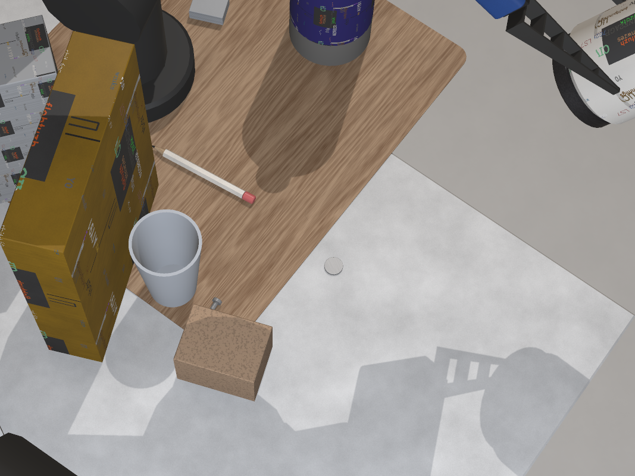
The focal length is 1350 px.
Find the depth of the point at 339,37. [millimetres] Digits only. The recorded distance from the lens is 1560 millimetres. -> 1560
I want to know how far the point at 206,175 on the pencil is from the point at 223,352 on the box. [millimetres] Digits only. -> 241
